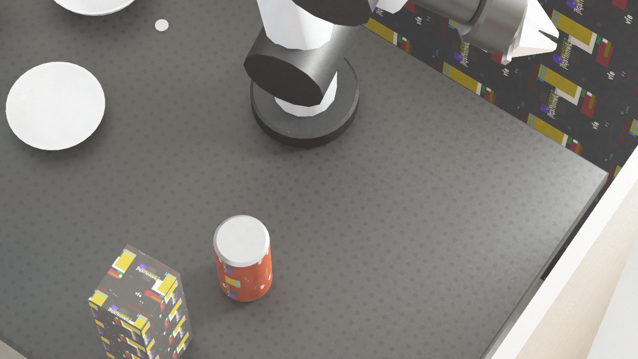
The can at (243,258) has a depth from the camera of 2.03 meters.
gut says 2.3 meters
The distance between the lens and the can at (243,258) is 2.03 meters.
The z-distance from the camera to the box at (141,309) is 1.9 meters.
